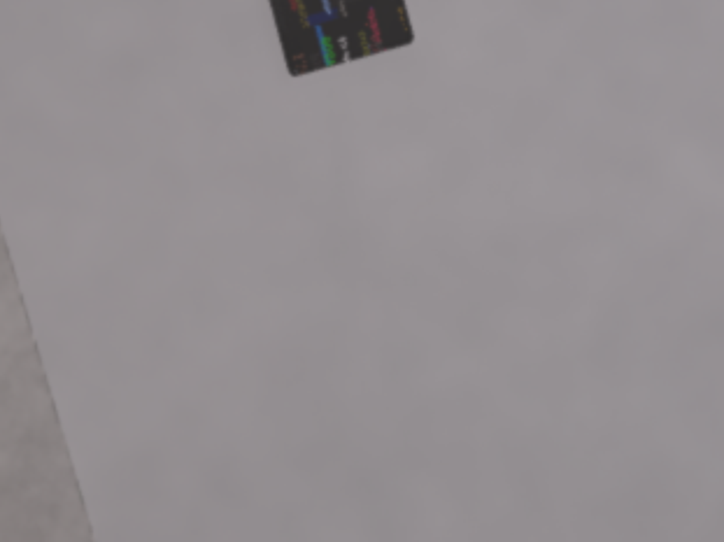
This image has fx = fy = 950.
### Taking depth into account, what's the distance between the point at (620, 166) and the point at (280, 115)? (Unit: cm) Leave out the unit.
14.1

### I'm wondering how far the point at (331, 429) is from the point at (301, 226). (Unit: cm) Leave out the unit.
8.5

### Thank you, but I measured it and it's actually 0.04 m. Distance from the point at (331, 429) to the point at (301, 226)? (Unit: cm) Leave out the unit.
4

